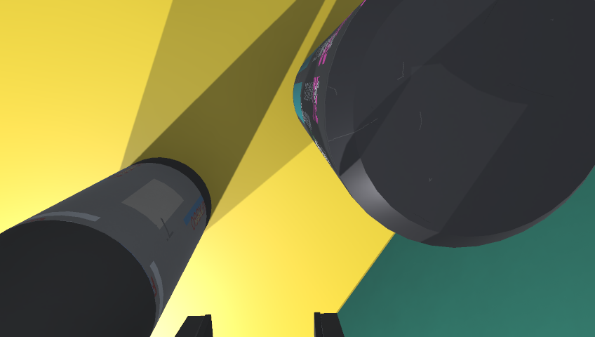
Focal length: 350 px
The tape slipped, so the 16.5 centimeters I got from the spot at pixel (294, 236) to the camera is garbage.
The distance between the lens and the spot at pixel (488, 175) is 6 centimeters.
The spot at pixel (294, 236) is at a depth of 20.5 centimeters.
